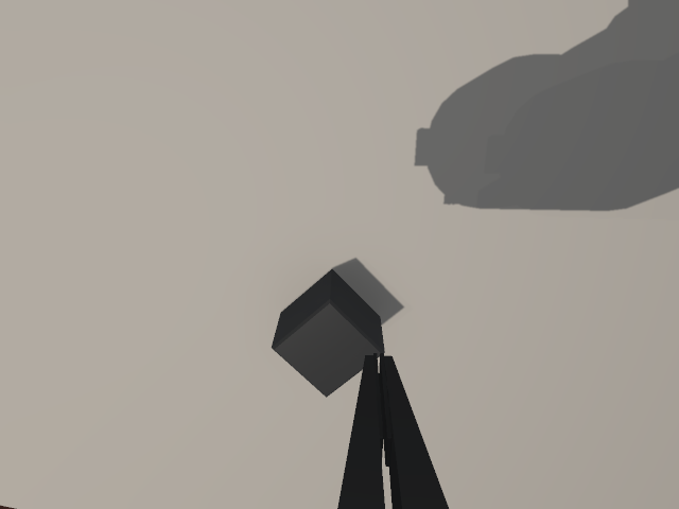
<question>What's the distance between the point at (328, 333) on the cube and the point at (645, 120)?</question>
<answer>19.9 cm</answer>
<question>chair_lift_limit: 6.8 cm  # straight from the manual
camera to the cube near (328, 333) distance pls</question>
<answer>26.1 cm</answer>
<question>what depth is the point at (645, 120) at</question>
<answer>26.1 cm</answer>
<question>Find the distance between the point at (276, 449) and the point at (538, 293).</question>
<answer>20 cm</answer>
